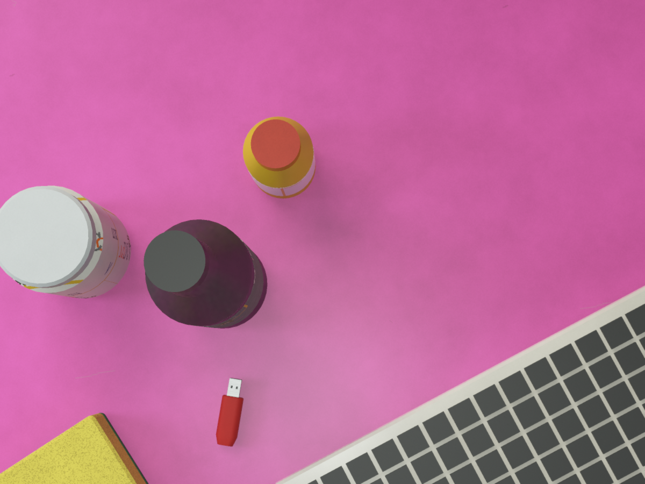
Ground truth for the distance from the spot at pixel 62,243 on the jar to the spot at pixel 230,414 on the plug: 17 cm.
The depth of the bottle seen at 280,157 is 70 cm.
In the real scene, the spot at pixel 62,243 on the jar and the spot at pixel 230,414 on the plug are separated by 17 cm, point to point.
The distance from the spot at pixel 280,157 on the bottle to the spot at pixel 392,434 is 20 cm.
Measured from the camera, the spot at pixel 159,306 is 64 cm away.
